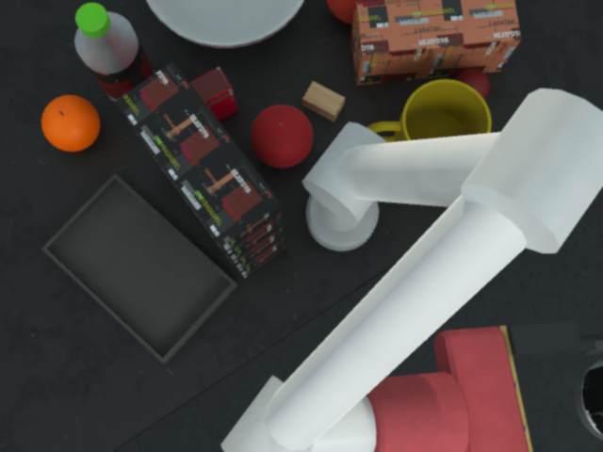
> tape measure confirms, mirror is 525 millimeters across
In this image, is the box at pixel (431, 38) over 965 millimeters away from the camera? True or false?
False.
